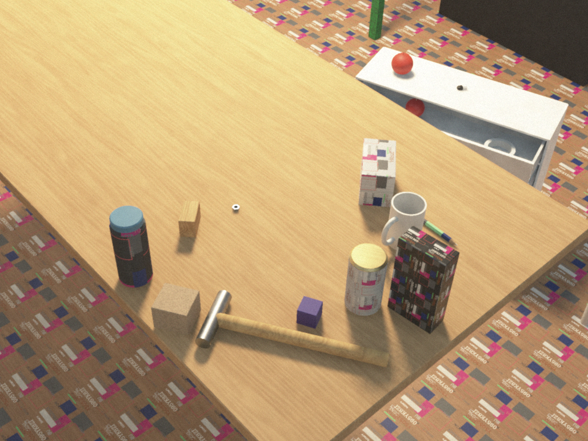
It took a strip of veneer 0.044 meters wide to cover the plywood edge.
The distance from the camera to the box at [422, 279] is 1.28 meters.
